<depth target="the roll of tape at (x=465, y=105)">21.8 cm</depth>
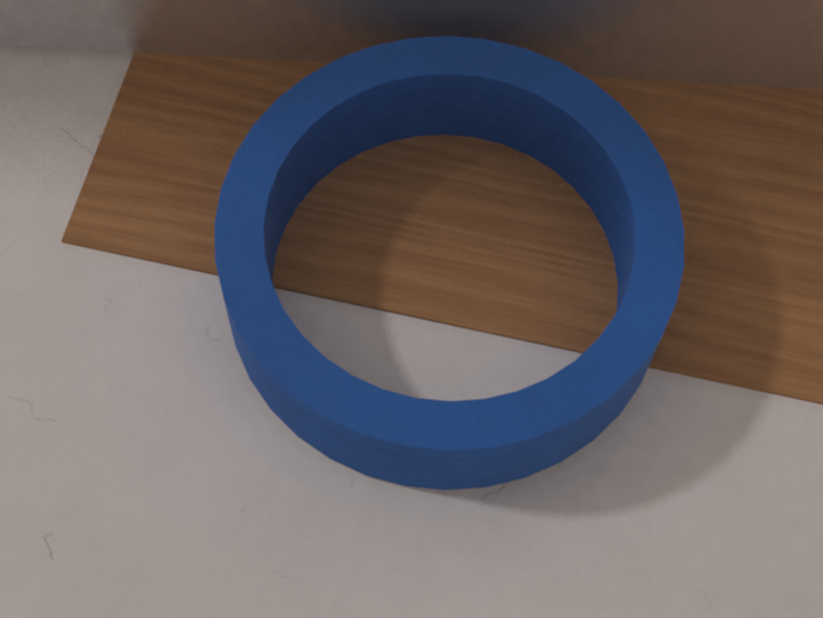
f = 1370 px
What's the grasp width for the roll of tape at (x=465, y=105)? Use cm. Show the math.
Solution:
Depth = 21.8 cm (given)
Endpoints: (229, 167), (654, 351)
Span in the image = sqrt((654 - 229)**2 + (351 - 167)**2) = 463 px
Physical span = depth * span in the image / focal length = 21.8 * 463 / 1370 = 7.4 cm
